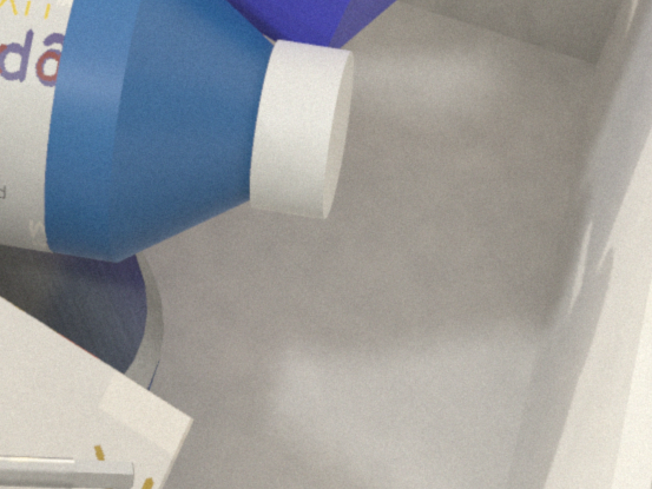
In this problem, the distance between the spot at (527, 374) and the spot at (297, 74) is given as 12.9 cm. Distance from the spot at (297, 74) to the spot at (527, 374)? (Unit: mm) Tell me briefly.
129mm
